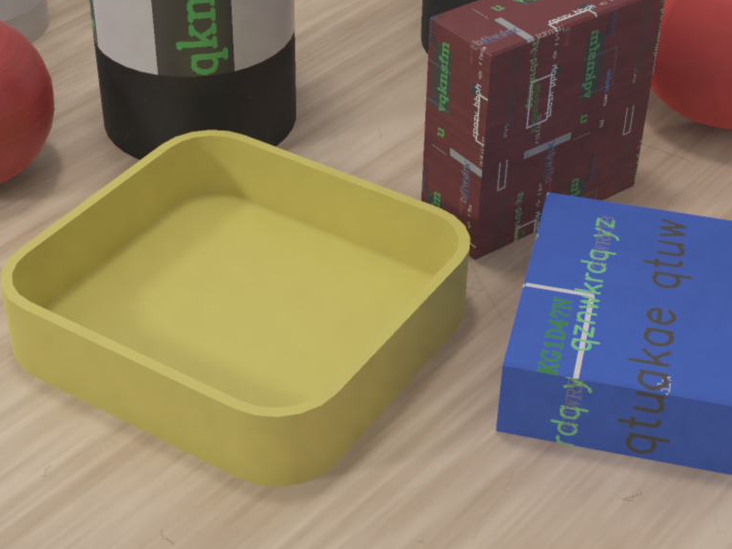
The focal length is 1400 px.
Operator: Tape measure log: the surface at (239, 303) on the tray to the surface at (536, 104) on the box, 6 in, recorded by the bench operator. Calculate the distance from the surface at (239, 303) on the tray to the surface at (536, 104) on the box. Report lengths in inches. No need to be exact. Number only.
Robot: 6
